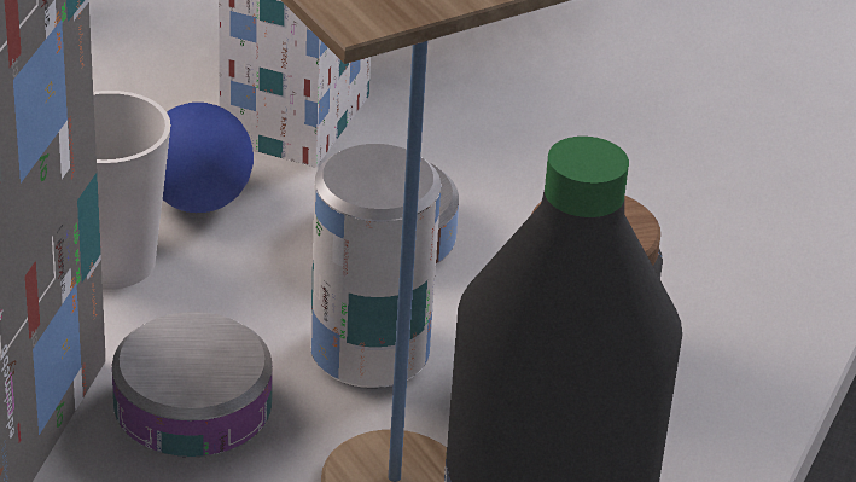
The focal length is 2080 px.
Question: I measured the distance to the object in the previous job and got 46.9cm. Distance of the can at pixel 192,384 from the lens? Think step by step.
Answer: Actual size ≈ 8.3 cm
Edges: (112, 384), (272, 384)
Size in the image = 272 − 112 = 160 px
Distance = focal length × actual size / size in the image = 2080 × 8.3 / 160 = 107.9 cm
